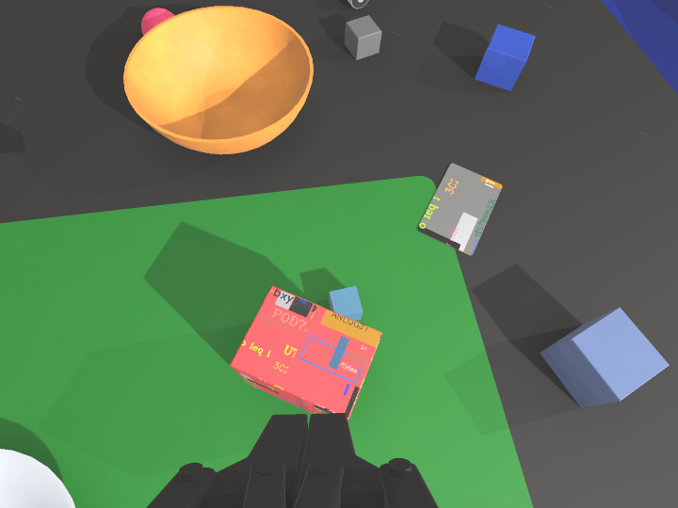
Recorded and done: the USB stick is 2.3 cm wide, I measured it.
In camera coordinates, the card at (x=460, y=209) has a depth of 40.4 cm.
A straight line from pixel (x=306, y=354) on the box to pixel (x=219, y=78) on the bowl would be 32.2 cm long.
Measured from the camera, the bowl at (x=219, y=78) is 45 cm away.
